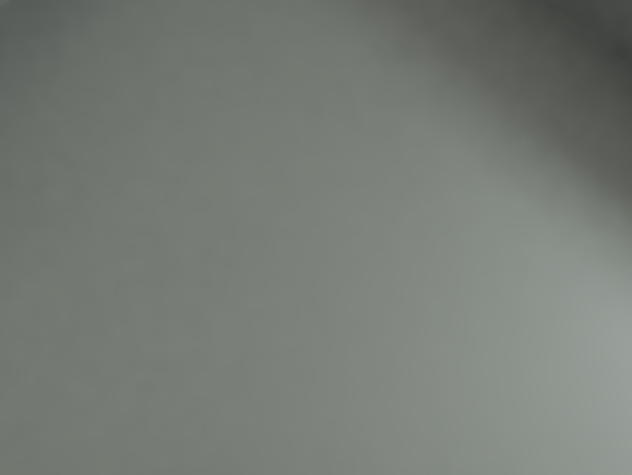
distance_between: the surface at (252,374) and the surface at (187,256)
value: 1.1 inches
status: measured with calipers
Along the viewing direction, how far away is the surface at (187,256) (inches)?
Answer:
6.7 inches
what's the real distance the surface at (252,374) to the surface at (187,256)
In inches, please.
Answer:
1.1 inches
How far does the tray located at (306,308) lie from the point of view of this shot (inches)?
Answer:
6.4 inches
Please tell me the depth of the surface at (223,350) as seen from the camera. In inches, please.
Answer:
6.4 inches
